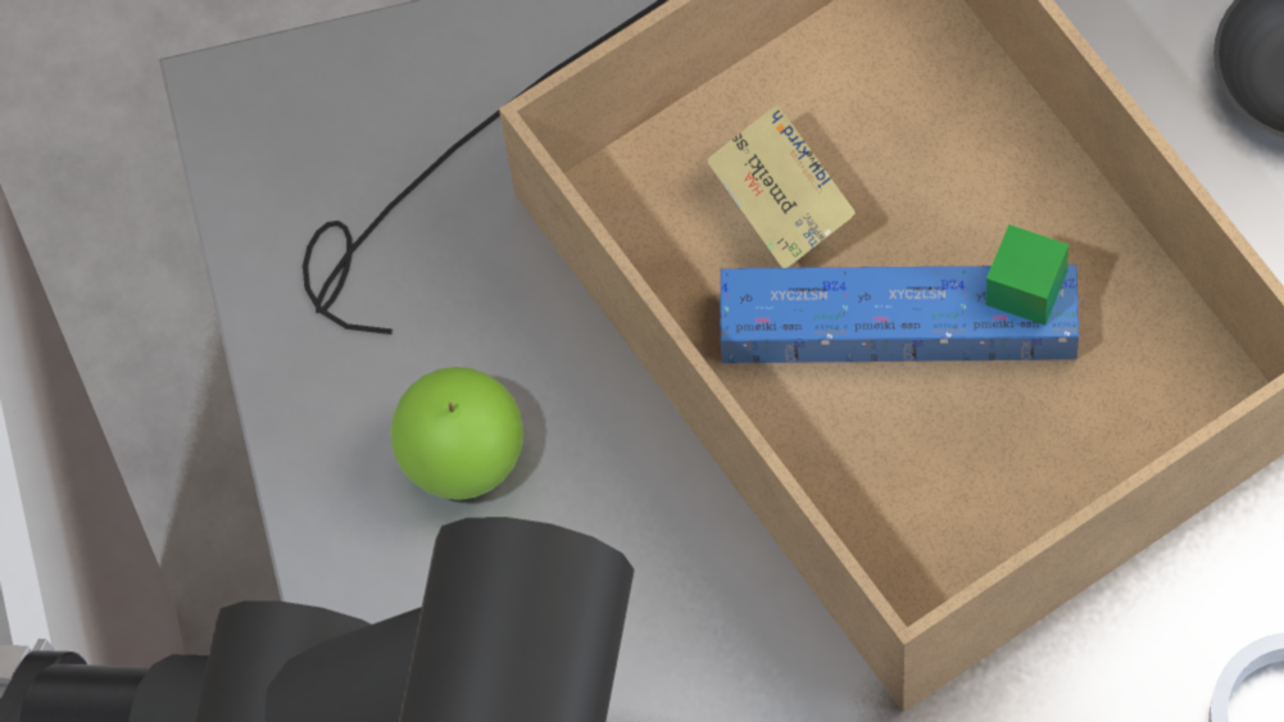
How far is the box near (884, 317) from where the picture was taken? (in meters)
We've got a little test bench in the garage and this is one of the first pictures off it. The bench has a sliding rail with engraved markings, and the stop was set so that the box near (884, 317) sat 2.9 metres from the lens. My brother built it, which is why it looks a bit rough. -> According to the information above, 2.9 metres.
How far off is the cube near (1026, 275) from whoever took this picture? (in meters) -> The camera is 2.87 metres from the cube near (1026, 275).
